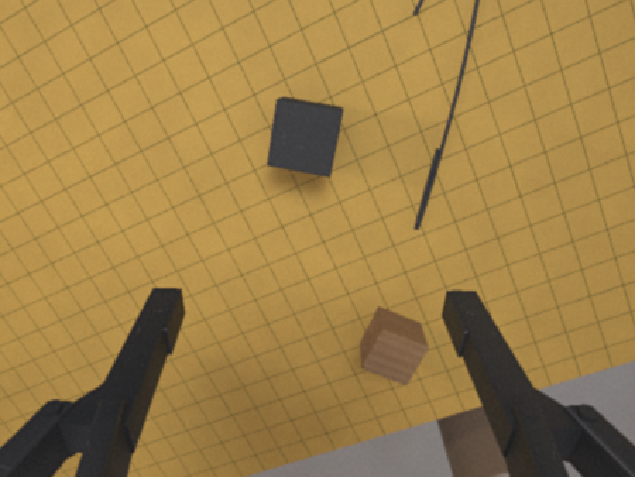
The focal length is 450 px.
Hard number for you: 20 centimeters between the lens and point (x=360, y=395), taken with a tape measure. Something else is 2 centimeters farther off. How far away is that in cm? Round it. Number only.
22

